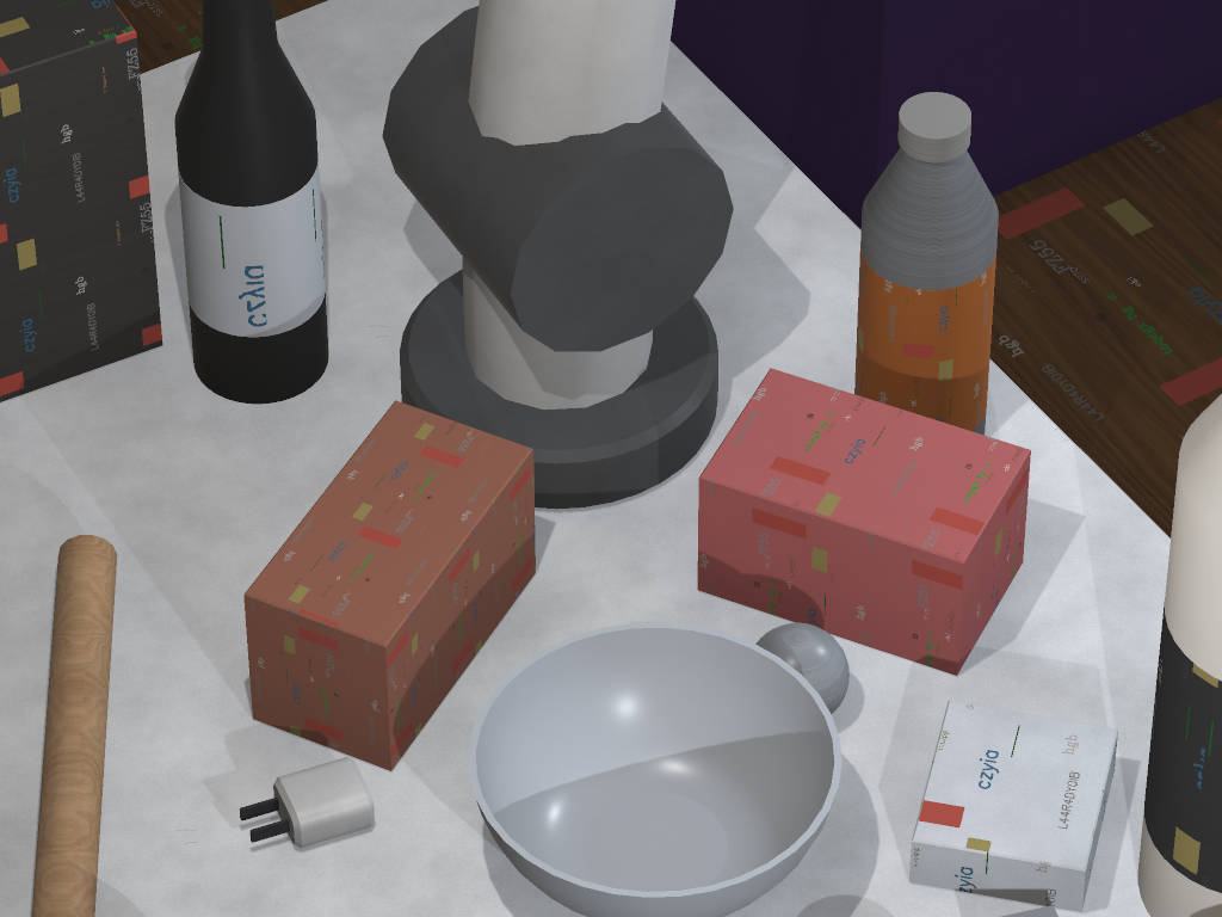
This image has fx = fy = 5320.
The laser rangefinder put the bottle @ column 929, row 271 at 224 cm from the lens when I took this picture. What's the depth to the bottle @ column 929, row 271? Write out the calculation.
Distance = 224.0 cm, as given
So the depth is 224.0 cm.
